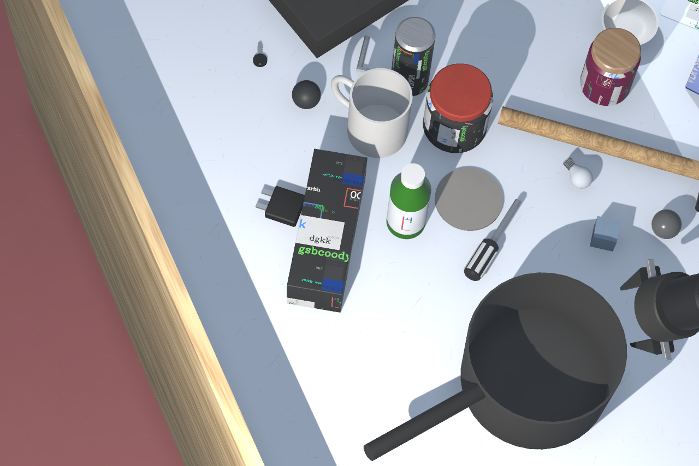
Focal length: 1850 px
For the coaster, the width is 0.09 m.
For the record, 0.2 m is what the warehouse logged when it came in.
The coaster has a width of 0.2 m.
